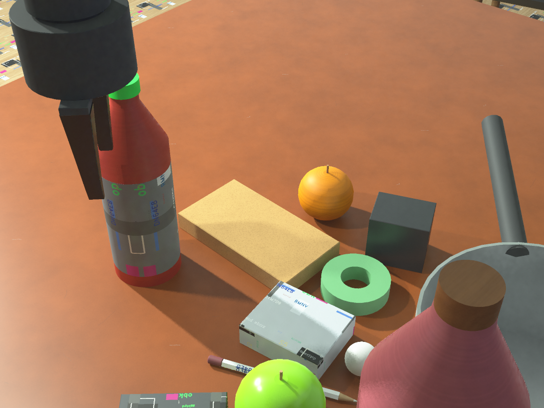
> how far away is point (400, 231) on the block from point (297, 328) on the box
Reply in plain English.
The distance from point (297, 328) on the box to point (400, 231) on the block is 156 mm.
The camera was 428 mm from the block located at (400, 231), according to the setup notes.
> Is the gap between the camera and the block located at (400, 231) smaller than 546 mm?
Yes
